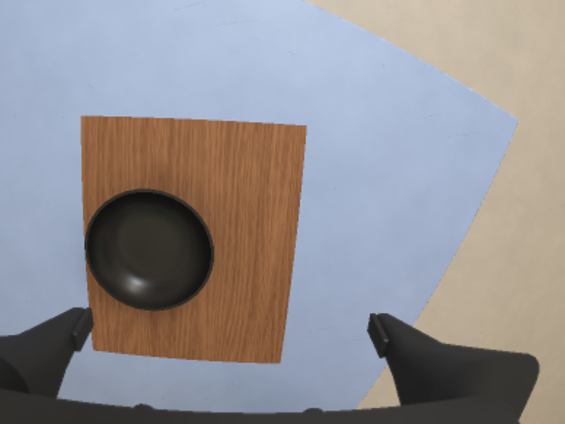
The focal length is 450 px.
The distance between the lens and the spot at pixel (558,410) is 145.9 centimeters.
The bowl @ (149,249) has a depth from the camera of 42.3 centimeters.
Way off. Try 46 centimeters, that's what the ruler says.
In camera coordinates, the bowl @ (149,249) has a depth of 46 centimeters.
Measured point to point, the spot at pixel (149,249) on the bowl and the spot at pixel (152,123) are 13.5 centimeters apart.
